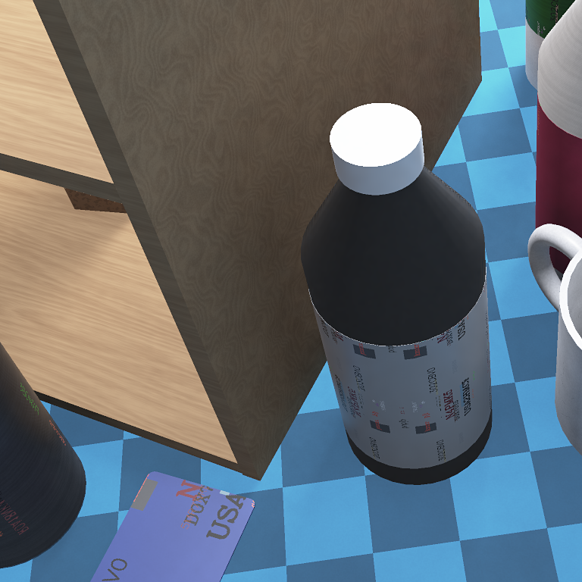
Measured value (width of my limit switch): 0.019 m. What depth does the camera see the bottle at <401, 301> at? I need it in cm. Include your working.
Real size ≈ 6.5 cm
Opposite edges: (315, 314), (486, 272)
Size in the image = √((486 − 315)² + (314 − 272)²) = 176 px
Focal length ≈ 1030 px
Depth = focal length × real size / size in the image = 1030 × 6.5 / 176 = 38.0 cm
